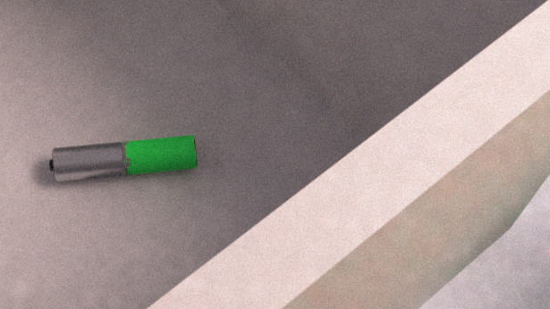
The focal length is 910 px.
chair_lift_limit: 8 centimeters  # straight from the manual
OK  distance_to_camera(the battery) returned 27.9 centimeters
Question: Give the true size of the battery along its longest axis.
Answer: 4.5 centimeters.

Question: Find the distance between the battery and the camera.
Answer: 27.9 centimeters.

